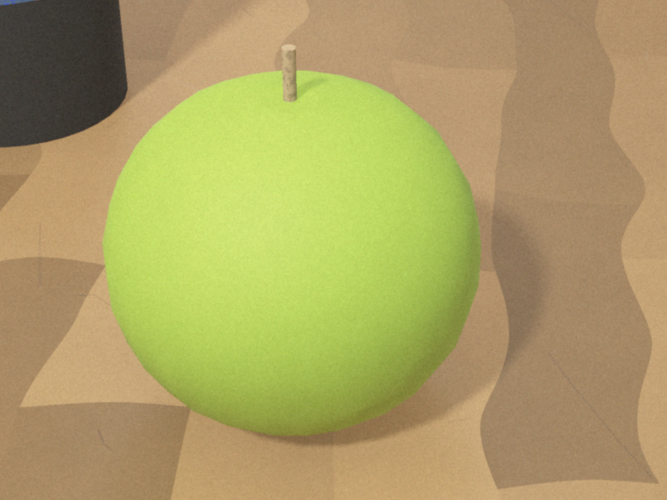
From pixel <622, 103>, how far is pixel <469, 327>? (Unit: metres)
0.114 m

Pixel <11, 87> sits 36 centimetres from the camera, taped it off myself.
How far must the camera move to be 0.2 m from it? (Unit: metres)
0.16 m

